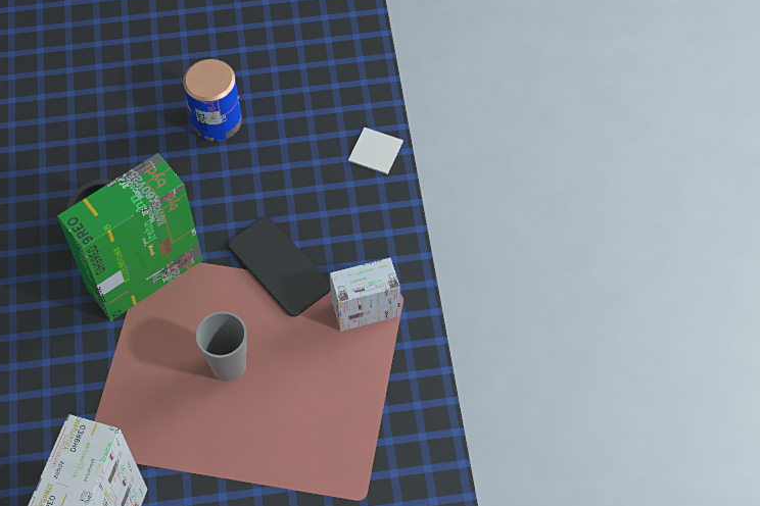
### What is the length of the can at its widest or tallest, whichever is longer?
I'd put the can at 0.4 feet.

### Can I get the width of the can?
About 0.2 feet.

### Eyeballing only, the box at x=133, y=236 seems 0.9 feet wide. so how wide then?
roughly 0.5 feet

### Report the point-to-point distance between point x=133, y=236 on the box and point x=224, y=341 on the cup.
My estimate is 0.6 feet.

